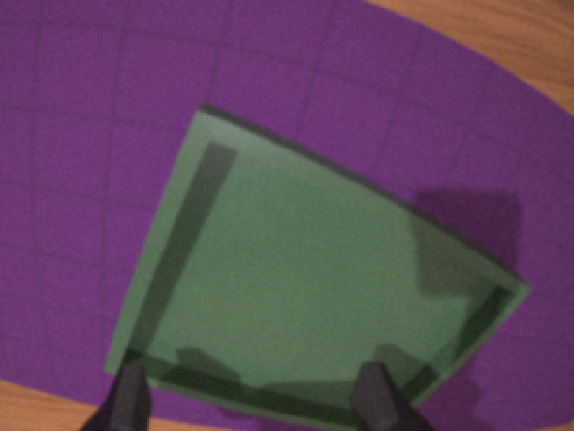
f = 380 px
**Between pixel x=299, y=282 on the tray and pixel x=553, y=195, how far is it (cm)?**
Roughly 11.6 cm.

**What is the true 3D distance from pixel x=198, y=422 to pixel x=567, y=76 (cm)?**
About 23.7 cm apart.

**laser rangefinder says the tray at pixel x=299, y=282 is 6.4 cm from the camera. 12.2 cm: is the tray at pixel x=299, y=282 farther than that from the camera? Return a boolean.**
false

